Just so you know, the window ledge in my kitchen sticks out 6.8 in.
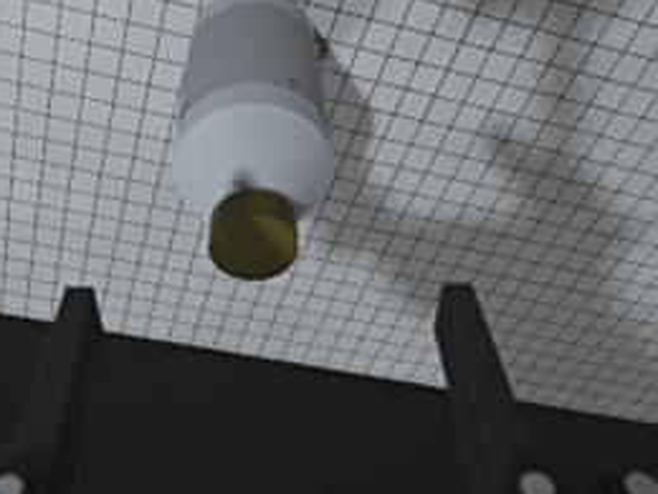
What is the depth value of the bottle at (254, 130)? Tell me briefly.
I'd say 9.7 in.

